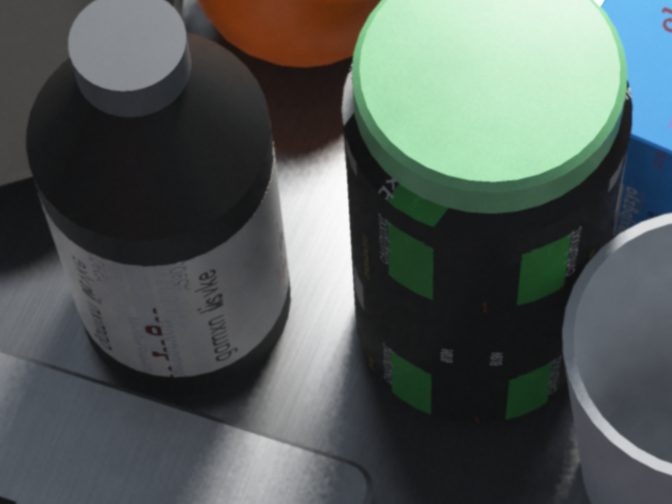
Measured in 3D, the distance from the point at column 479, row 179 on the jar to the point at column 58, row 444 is 18.7 cm.
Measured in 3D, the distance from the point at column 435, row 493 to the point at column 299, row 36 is 15 cm.
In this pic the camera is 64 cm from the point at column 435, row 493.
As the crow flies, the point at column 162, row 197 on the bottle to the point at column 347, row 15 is 13.2 cm.
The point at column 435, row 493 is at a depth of 64 cm.
